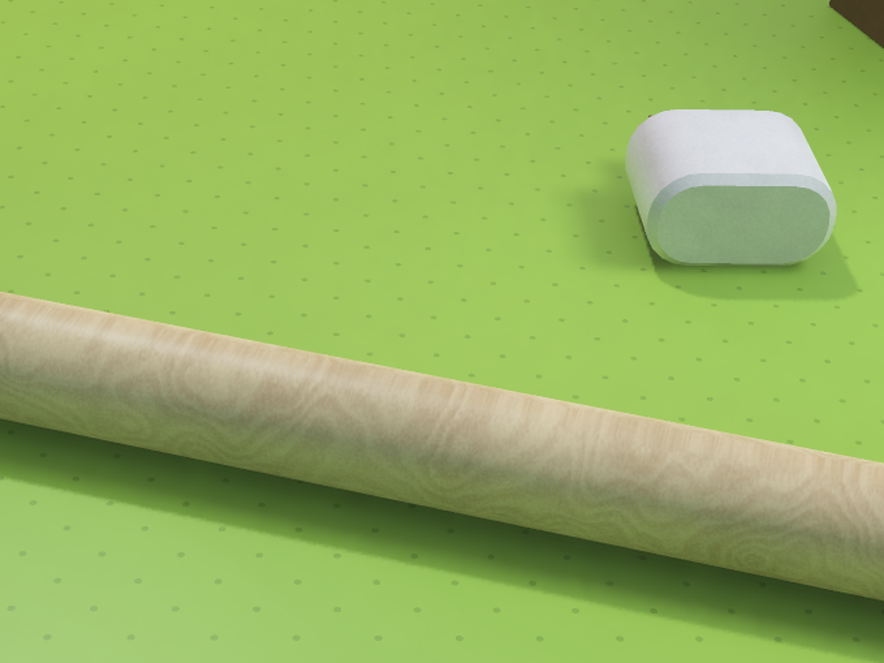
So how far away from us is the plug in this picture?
16.4 inches
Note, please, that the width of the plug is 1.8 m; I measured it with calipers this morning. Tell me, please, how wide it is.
1.8 m can't be right. It looks like about 1.8 inches.
